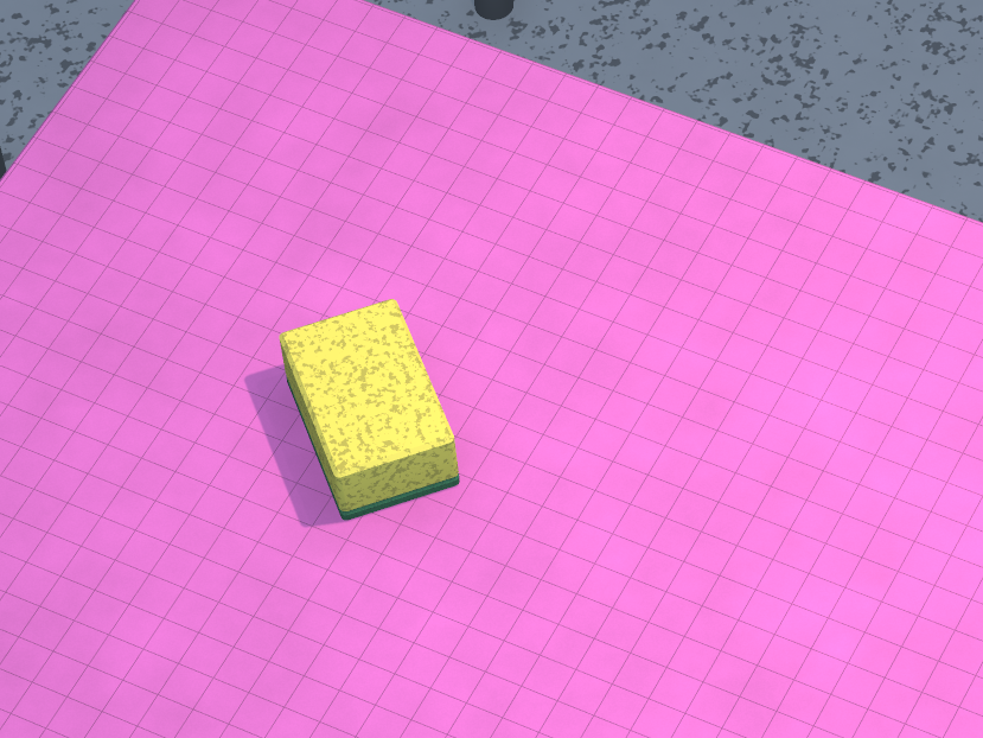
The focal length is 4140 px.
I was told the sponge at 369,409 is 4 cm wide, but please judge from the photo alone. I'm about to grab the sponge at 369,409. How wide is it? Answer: Roughly 6 cm
